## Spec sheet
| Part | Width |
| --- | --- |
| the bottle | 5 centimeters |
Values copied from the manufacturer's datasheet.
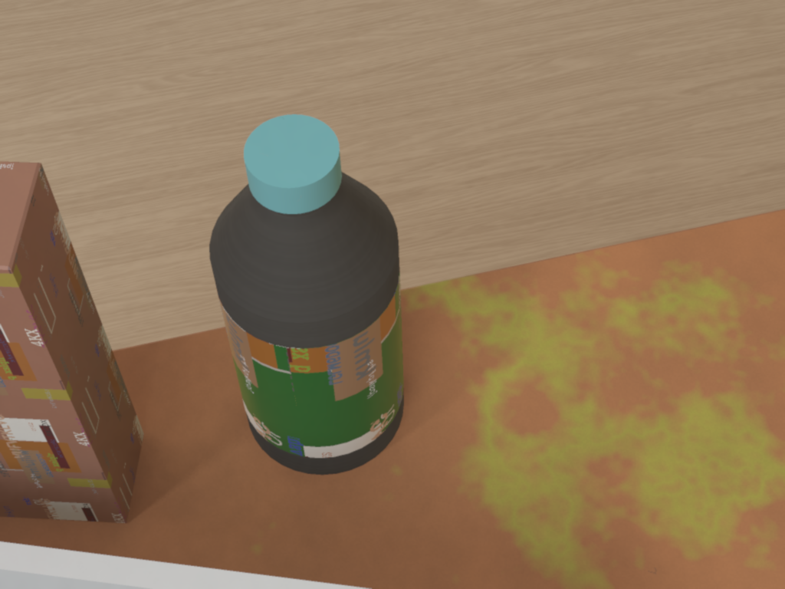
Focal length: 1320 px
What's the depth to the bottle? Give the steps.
True size ≈ 5.0 cm (as stated)
Edges: (222, 314), (399, 274)
Apparent size = √((399 - 222)² + (314 - 274)²) = 181 px
Depth = focal length · true size / apparent size = 1320 · 5.0 / 181 = 36.5 cm
